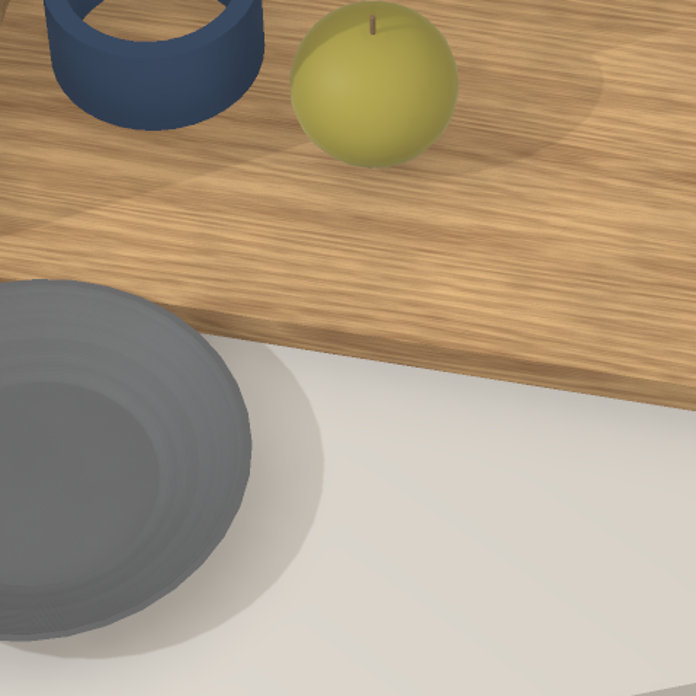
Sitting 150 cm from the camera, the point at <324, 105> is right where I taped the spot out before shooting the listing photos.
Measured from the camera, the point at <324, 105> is 150 cm away.
